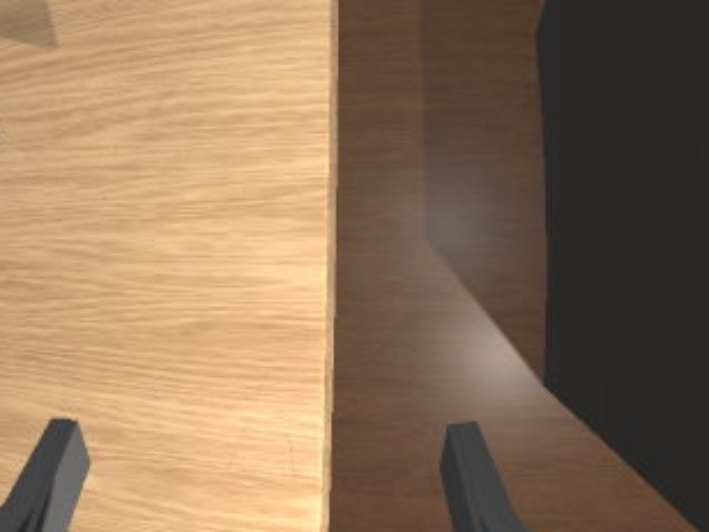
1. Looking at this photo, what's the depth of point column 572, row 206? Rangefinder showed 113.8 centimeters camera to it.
113.8 centimeters.
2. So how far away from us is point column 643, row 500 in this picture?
137.6 centimeters.
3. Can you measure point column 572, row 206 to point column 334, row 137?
82.3 centimeters.
